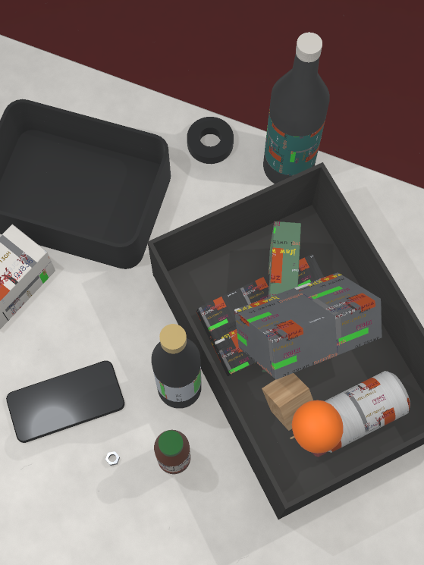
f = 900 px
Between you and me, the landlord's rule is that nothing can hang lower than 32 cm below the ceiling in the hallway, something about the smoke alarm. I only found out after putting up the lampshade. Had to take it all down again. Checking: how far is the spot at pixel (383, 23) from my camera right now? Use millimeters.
About 2414 mm

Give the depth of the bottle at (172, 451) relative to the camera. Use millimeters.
About 1082 mm

